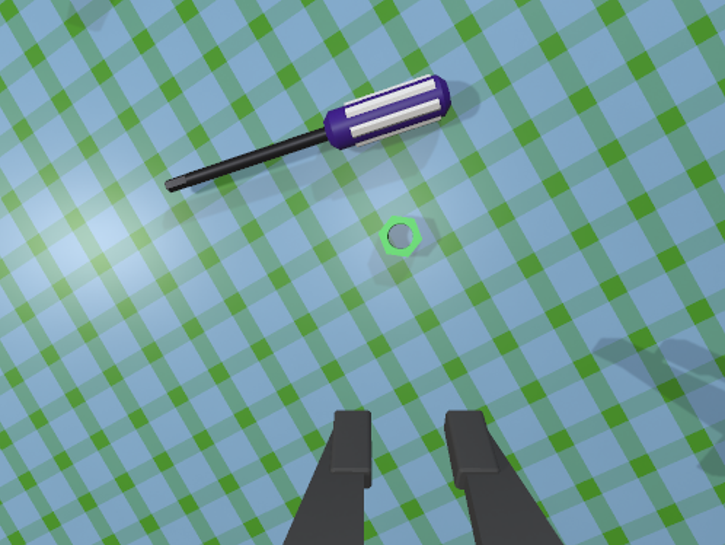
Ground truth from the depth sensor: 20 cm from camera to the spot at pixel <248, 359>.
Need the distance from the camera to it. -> 20 cm
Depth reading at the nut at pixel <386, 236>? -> 17.8 cm
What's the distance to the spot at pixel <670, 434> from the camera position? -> 18 cm
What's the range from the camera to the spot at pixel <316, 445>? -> 20 cm
